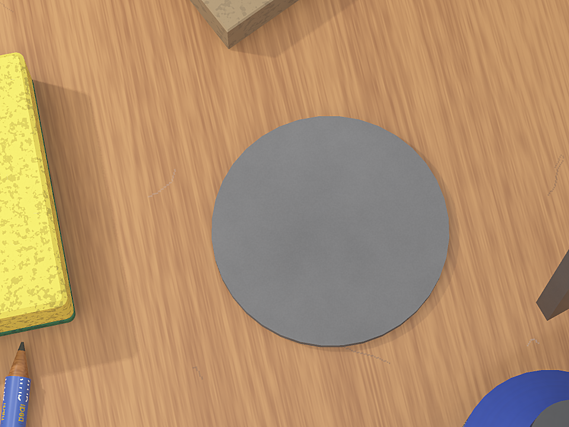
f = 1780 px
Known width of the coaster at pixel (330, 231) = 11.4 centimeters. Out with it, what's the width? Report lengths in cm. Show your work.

Actual span = 11.4 cm (from the question)
So the width is 11.4 cm.
